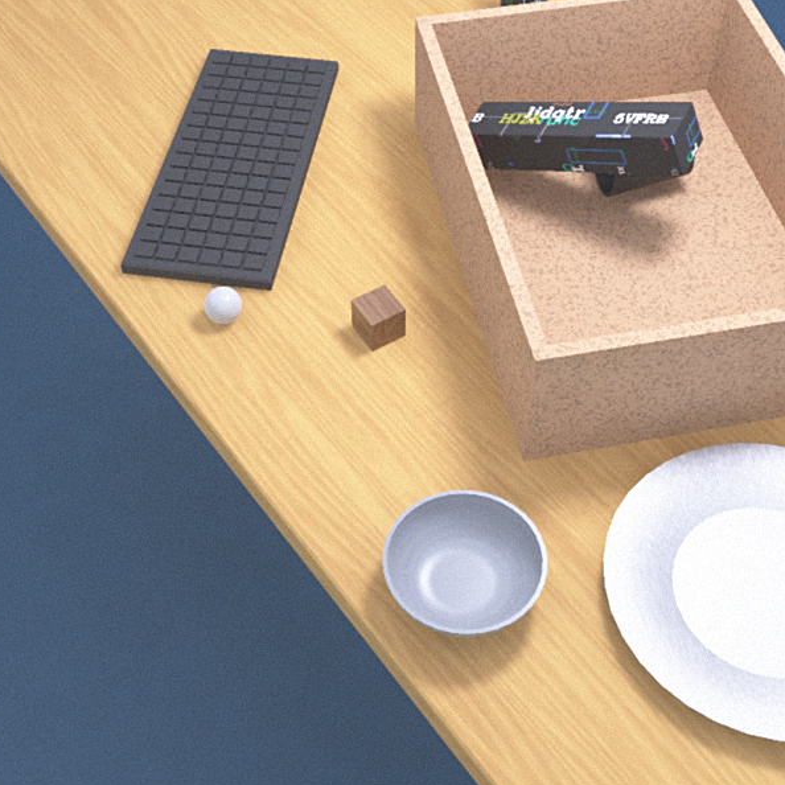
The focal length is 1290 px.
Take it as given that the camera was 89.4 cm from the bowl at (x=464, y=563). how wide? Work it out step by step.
Distance from the camera ≈ 89.4 cm (your figure)
Edge pixels: (383, 563), (546, 563)
Span in pixels = 546 − 383 = 163 px
Actual span = distance from the camera × span in pixels ÷ focal length = 89.4 × 163 ÷ 1290 = 11.3 cm
